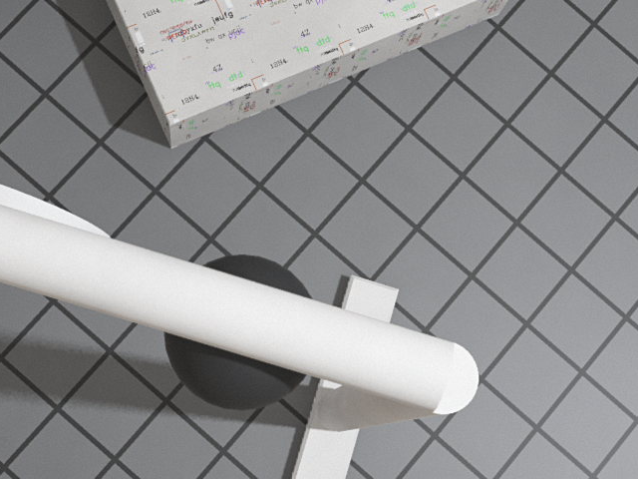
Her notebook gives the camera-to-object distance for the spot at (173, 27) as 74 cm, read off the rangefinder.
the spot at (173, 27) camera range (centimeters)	74
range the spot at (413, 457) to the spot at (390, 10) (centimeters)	26.6
